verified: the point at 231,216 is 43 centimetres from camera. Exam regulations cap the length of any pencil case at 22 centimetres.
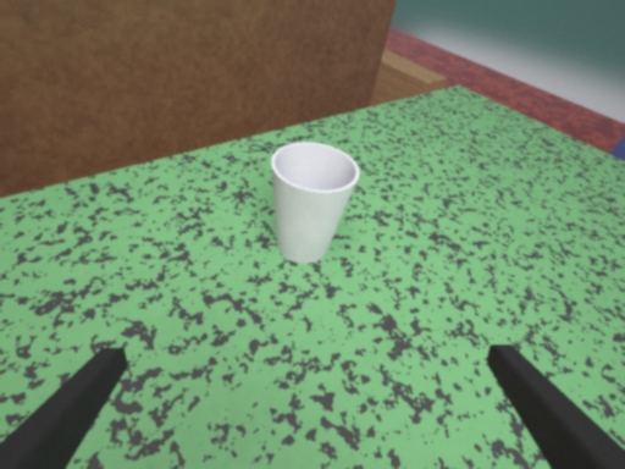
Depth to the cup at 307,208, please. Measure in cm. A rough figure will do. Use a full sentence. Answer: The depth of the cup at 307,208 is 32 centimetres.
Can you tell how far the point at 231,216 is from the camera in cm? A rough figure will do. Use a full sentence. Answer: The distance from the camera to the point at 231,216 is 43 centimetres.
